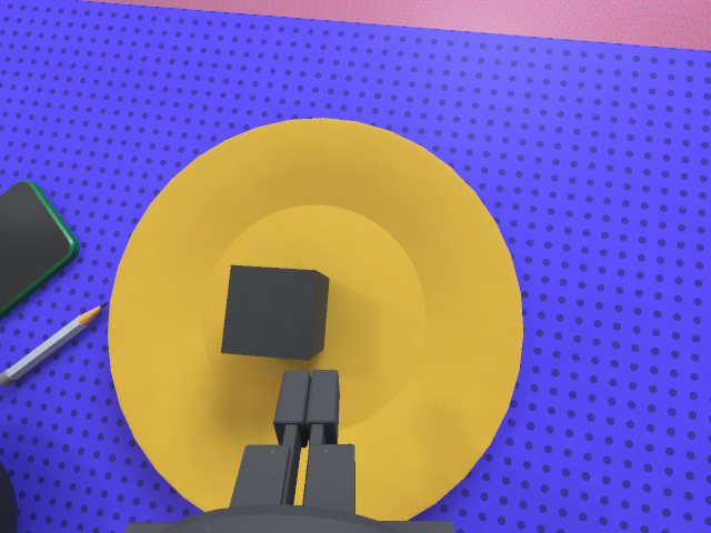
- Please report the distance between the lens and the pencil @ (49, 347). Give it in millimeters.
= 242
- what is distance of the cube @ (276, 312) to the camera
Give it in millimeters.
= 189
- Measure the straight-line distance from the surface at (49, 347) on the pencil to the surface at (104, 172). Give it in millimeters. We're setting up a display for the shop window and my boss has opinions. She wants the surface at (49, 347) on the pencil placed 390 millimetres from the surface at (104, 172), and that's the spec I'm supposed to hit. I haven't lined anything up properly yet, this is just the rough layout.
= 133
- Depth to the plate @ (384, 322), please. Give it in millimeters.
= 232
